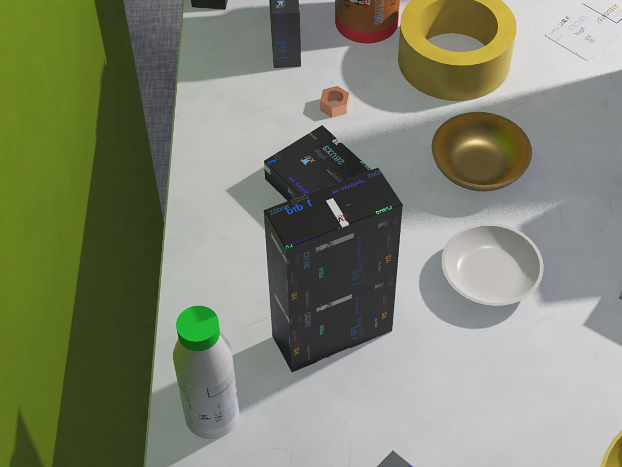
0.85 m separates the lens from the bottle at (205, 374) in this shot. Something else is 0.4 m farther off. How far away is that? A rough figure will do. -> 1.25 m.
